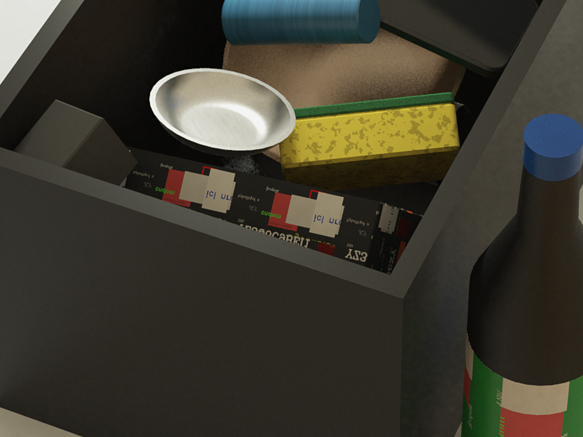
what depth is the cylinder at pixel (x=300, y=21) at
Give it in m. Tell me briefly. Looks like 1.62 m.
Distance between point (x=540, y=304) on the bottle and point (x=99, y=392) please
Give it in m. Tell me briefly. The distance is about 0.29 m.
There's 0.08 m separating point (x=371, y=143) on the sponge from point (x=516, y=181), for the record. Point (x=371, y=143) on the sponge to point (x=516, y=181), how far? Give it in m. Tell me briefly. The stated value is 0.08 m.
